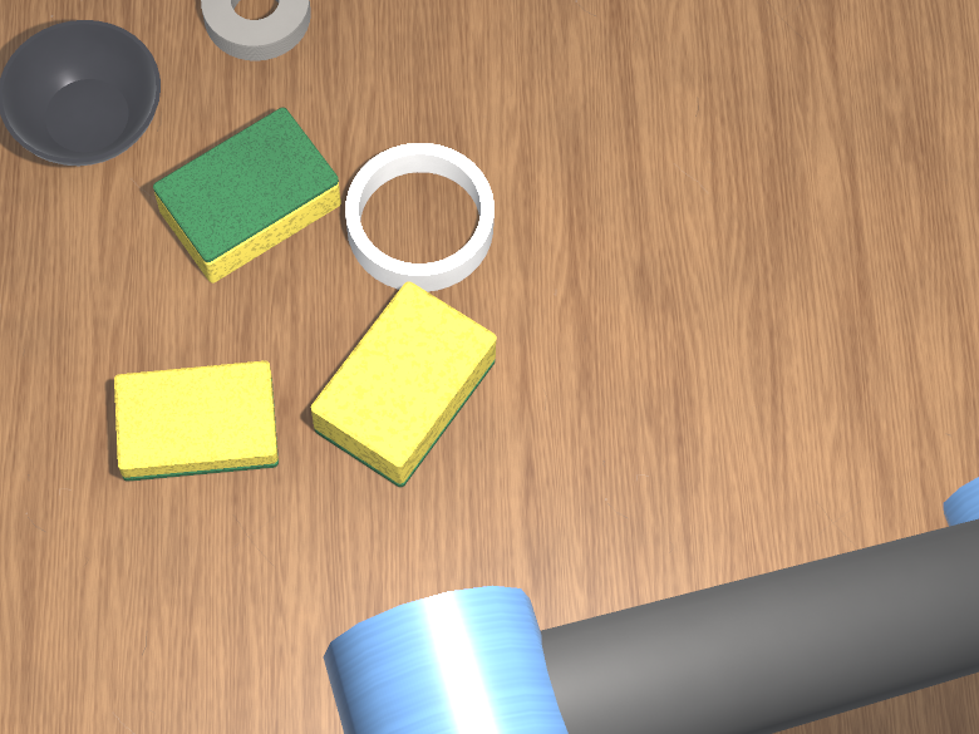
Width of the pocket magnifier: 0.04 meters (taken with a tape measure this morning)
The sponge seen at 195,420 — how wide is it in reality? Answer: 0.07 meters
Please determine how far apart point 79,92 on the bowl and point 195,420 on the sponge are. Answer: 0.25 meters
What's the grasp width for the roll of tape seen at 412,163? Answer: 0.09 meters
